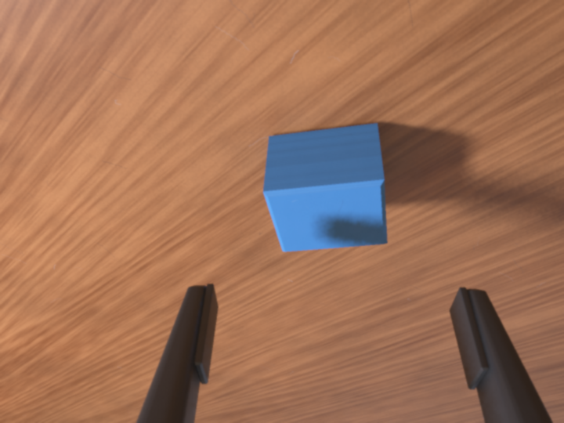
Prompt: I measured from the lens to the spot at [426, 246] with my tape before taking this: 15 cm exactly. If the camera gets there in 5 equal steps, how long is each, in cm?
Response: 3 cm

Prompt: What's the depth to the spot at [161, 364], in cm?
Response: 8 cm

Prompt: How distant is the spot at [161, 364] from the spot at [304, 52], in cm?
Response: 6.8 cm

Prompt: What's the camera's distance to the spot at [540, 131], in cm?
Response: 11.4 cm

